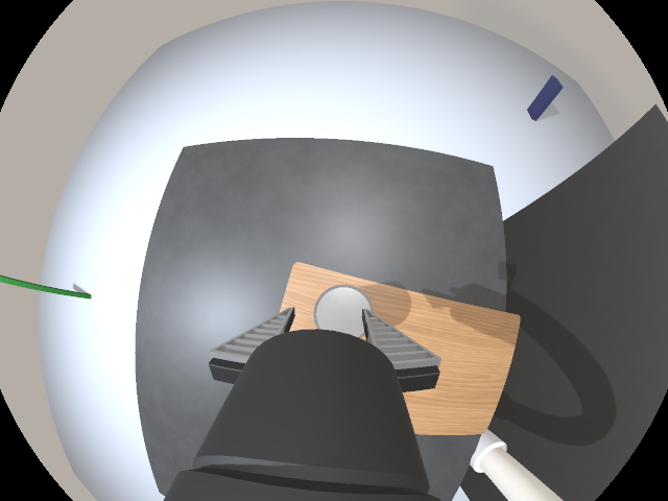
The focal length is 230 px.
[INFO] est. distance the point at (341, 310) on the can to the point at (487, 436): 0.481 m.
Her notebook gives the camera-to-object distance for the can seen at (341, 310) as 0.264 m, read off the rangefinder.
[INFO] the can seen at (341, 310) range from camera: 0.264 m.
